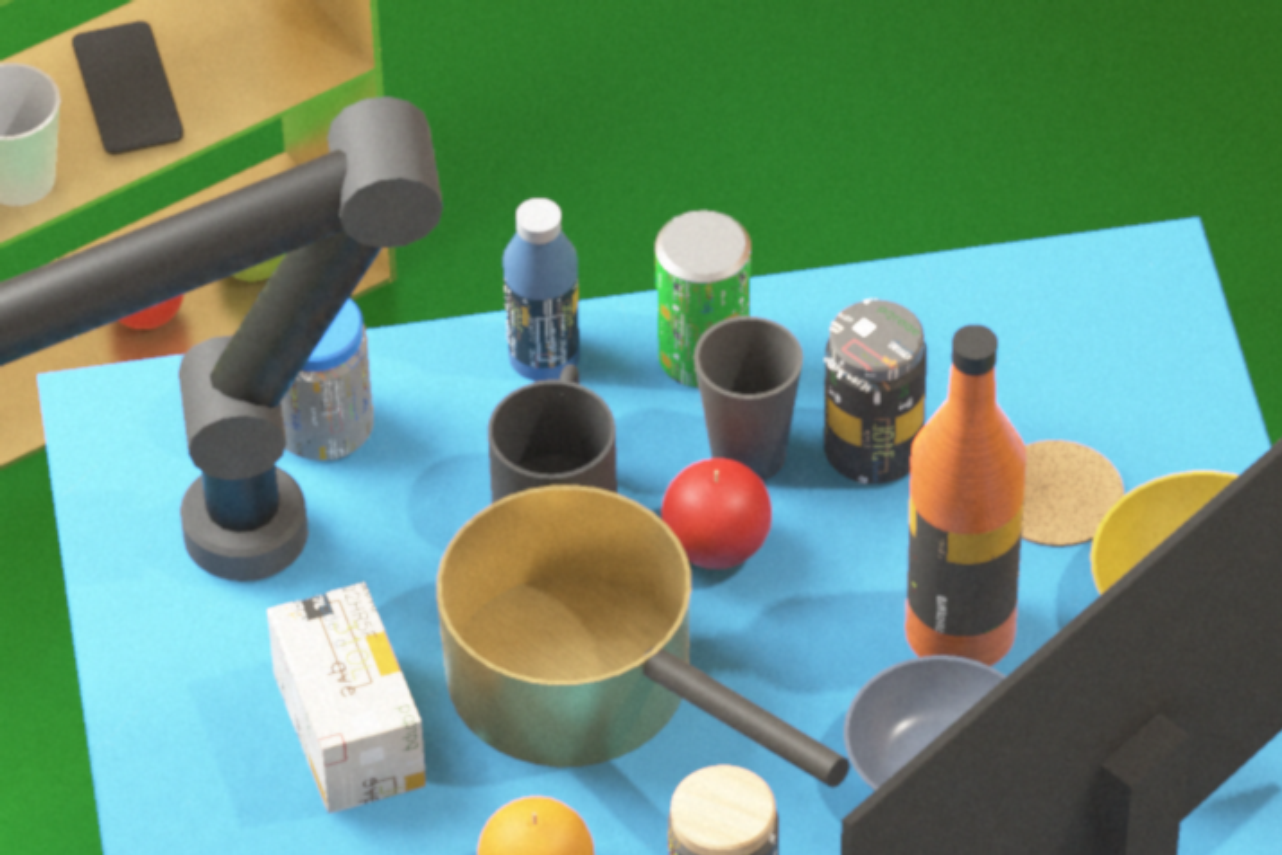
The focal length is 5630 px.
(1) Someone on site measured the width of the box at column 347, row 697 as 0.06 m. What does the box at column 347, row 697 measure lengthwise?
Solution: It's 0.11 m long.
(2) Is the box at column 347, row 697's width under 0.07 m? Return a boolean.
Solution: true
